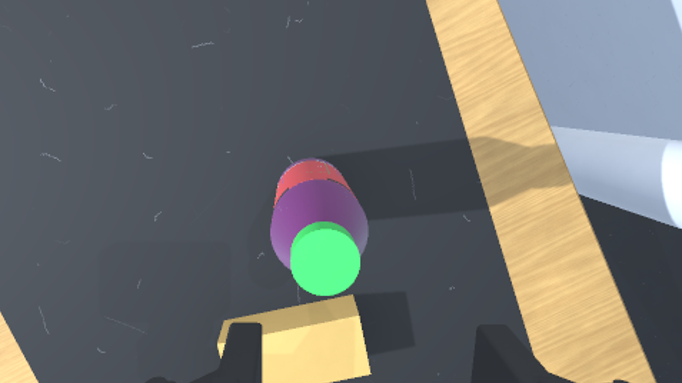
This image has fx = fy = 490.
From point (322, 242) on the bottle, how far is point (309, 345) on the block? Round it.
Approx. 17 centimeters
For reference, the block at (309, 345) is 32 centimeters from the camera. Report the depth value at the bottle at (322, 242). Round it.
Approx. 19 centimeters
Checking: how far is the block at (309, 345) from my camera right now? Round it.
32 centimeters
